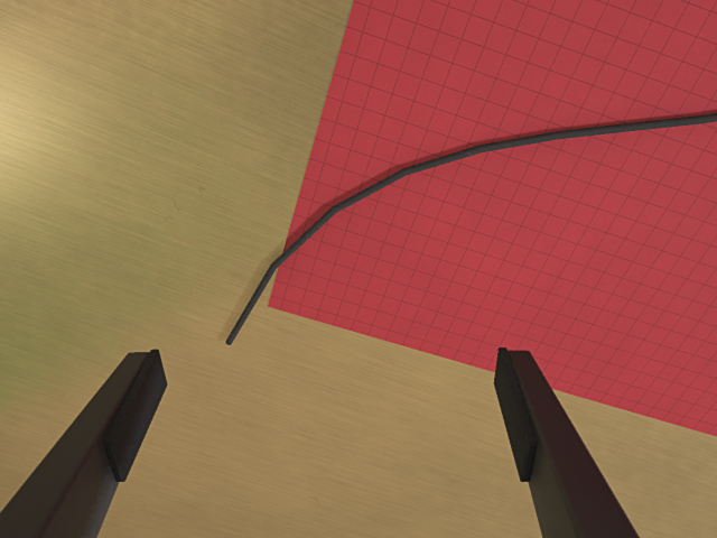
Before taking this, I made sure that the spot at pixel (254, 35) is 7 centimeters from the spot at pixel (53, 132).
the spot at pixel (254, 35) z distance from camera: 15.7 centimeters.
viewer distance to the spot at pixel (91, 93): 16.8 centimeters.
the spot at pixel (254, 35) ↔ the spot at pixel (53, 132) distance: 7 centimeters.
